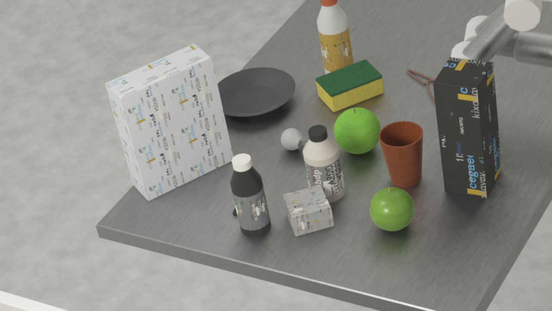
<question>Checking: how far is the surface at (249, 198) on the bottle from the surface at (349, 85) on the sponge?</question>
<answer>It comes to 38 cm.</answer>
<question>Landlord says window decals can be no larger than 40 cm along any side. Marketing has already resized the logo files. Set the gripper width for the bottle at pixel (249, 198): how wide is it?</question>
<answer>The bottle at pixel (249, 198): about 5 cm.</answer>
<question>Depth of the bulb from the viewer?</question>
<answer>237 cm, roughly.</answer>
